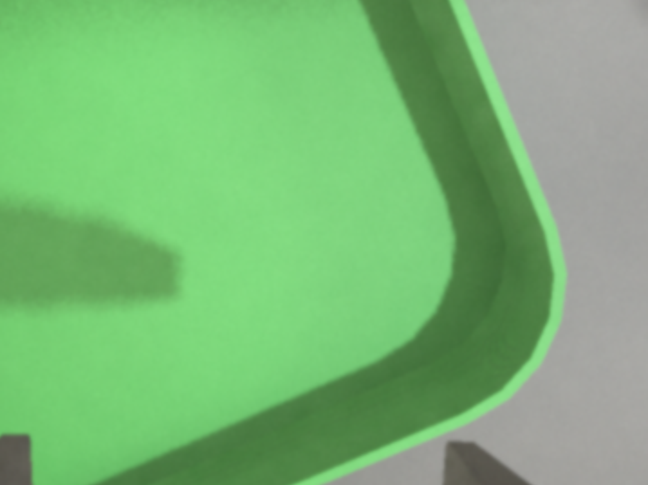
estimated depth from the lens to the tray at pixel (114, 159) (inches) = 9.3
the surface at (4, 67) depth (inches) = 8.8
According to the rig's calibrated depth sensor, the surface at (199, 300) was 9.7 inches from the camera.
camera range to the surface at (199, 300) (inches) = 9.7
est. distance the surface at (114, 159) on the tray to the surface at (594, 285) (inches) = 7.5
